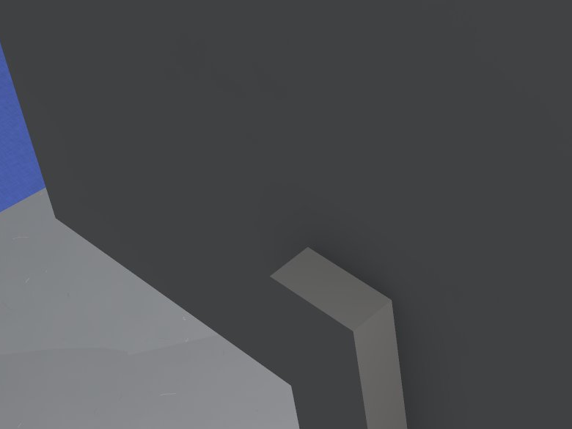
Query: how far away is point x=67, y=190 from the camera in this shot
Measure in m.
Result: 0.95 metres.
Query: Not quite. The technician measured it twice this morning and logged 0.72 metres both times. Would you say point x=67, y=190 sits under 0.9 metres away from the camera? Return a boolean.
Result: True
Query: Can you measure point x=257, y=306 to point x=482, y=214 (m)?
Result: 0.18 metres.
